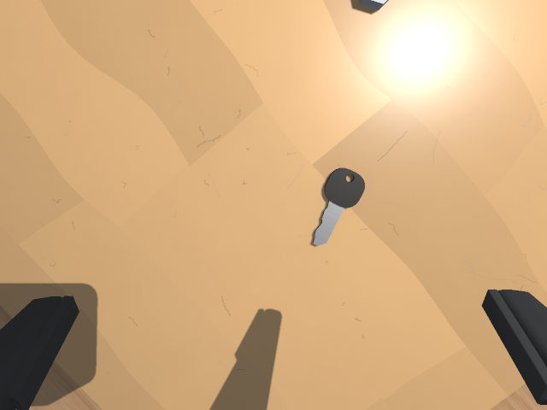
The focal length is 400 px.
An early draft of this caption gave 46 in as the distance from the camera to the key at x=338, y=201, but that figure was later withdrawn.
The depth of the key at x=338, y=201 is 7.7 in.
